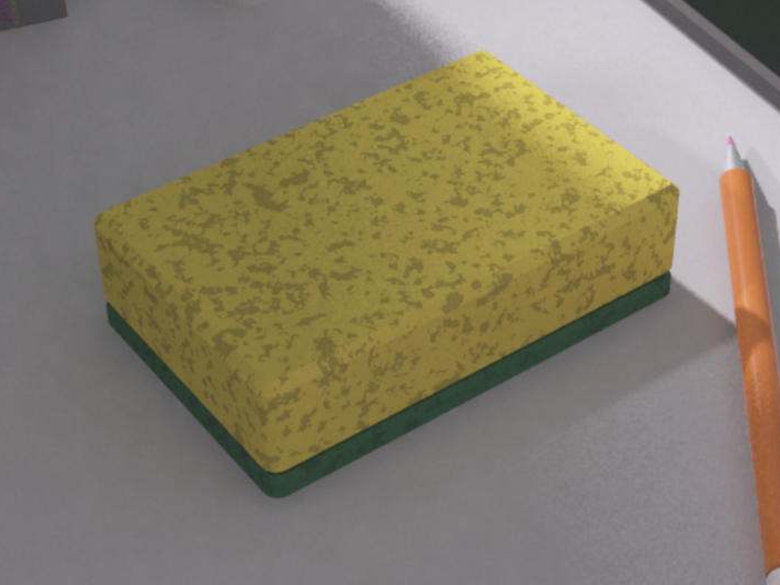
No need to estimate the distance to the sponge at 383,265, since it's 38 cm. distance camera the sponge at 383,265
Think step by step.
Distance from the camera = 38.0 cm (your figure)
So the depth is 38.0 cm.
